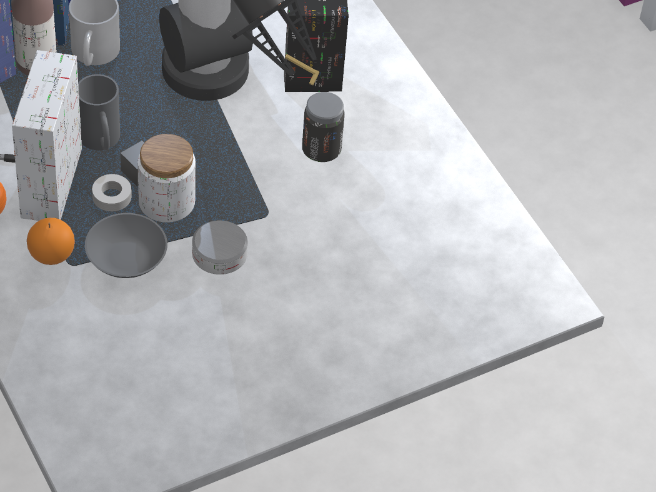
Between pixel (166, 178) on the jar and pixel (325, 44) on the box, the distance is 38 cm.
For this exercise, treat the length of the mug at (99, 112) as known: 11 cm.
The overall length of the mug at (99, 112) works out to 11 cm.
